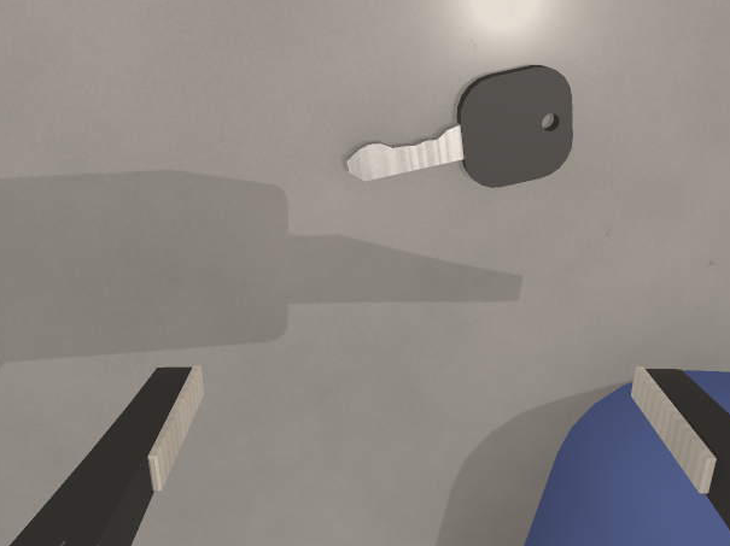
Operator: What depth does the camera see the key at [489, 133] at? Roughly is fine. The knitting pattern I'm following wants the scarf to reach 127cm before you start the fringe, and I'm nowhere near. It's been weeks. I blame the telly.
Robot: 14cm.
